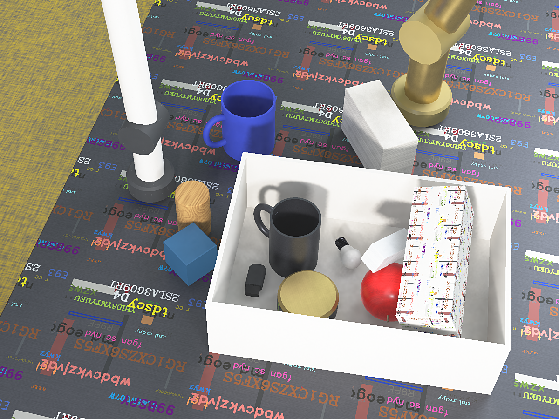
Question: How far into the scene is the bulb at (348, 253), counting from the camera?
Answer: 4.4 feet

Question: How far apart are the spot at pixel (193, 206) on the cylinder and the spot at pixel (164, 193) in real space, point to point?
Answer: 0.4 feet

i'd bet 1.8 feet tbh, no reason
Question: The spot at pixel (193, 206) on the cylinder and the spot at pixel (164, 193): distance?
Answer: 0.4 feet

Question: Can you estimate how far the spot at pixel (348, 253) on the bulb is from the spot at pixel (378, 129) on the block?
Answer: 0.7 feet

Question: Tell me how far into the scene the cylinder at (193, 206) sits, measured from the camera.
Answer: 4.3 feet

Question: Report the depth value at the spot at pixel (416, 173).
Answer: 4.8 feet

